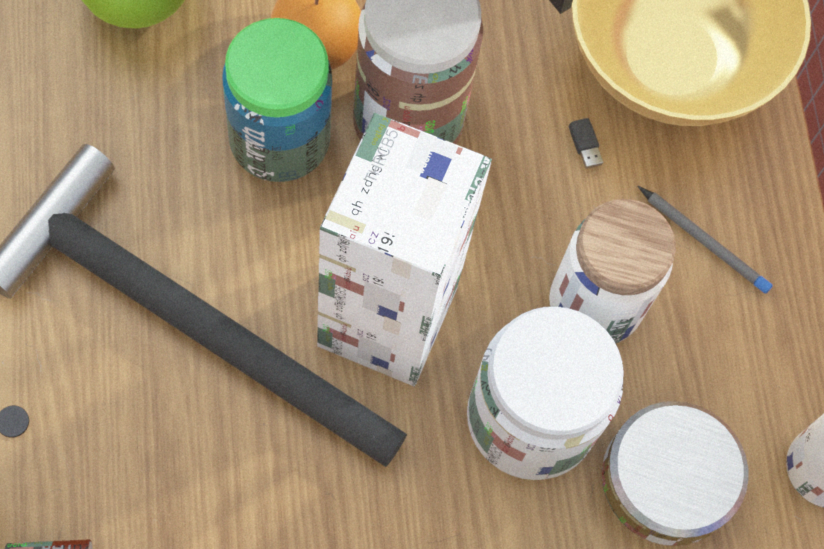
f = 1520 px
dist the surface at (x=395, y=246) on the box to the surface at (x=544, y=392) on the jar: 14 centimetres.
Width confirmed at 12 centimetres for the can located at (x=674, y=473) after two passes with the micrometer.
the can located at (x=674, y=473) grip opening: 12 centimetres.
